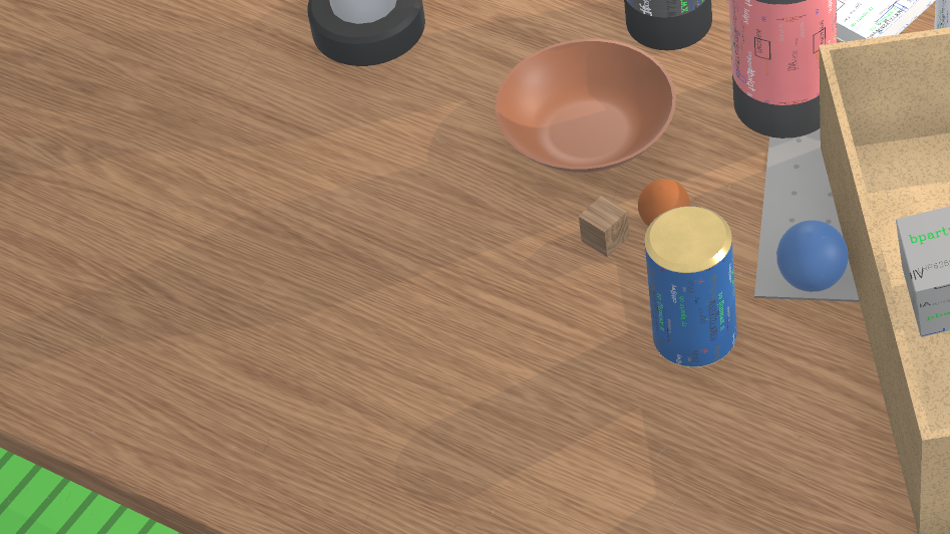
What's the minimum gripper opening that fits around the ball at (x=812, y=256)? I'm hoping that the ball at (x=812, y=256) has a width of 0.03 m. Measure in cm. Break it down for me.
Distance ~ 209.9 cm
Edge pixels: (787, 230), (837, 280)
Apparent size = sqrt((837 - 787)**2 + (280 - 230)**2) = 71 px
Focal length ~ 2680 px
Actual size = distance * apparent size / focal length = 209.9 * 71 / 2680 = 5.6 cm
